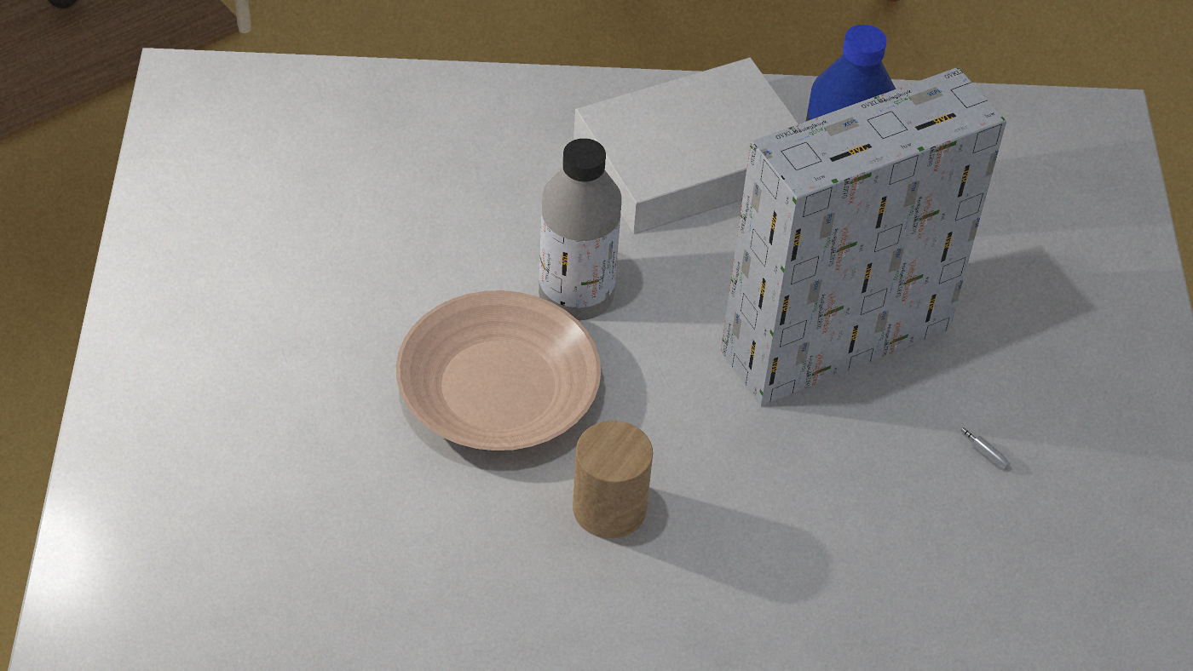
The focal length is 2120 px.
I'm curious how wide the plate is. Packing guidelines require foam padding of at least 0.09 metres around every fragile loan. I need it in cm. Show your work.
Depth ≈ 152.3 cm
Edge pixels: (396, 370), (600, 370)
Size in the image = 600 − 396 = 204 px
Real size = depth × size in the image / focal length = 152.3 × 204 / 2120 = 14.7 cm
